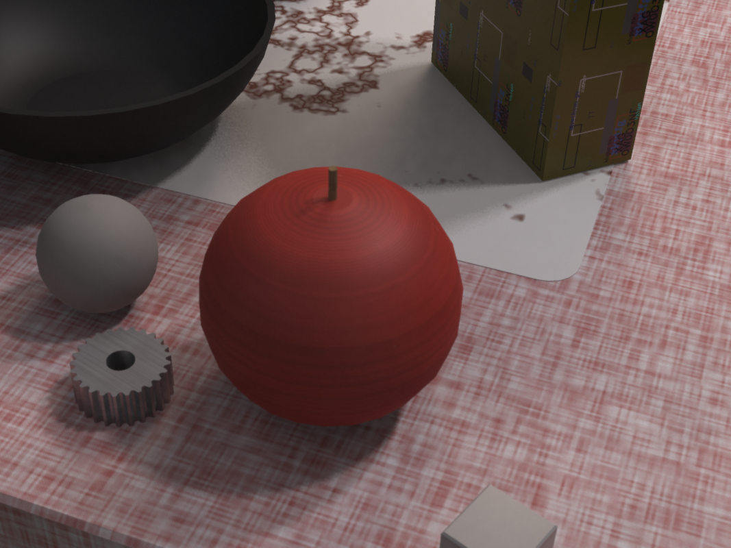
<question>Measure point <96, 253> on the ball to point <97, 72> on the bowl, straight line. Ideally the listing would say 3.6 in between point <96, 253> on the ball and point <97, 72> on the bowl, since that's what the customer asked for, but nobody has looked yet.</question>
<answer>6.5 in.</answer>
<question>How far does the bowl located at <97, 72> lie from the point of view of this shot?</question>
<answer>20.2 in.</answer>
